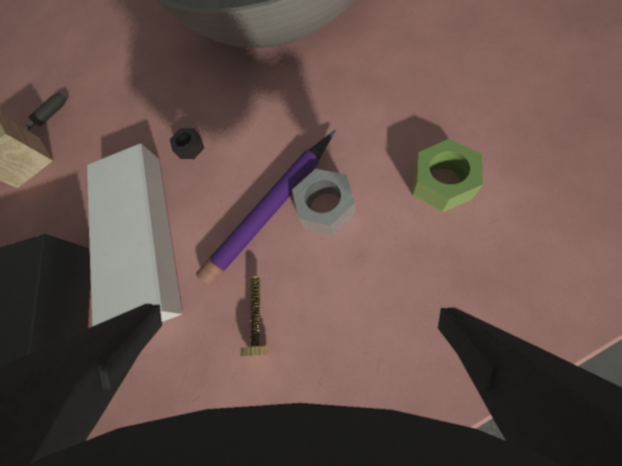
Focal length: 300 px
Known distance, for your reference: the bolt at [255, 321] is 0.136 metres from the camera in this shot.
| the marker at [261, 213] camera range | 0.152 metres |
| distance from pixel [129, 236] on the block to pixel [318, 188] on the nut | 0.1 metres |
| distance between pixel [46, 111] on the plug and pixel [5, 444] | 0.26 metres |
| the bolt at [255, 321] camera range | 0.136 metres |
